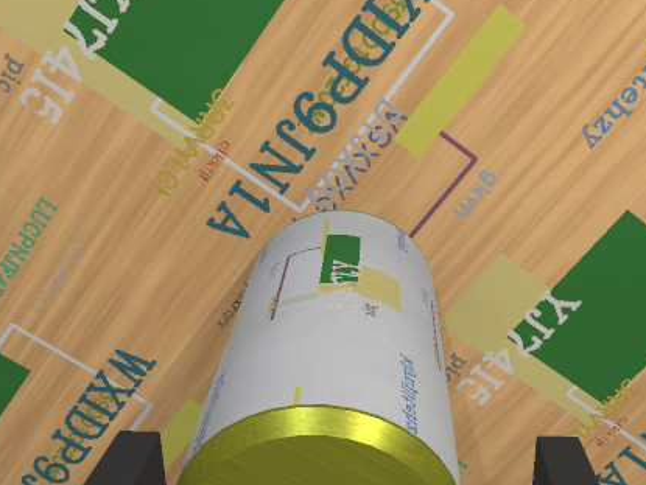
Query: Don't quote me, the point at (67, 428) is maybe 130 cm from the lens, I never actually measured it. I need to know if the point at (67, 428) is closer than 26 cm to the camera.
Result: No
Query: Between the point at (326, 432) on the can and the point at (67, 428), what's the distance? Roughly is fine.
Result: I get 19 cm.
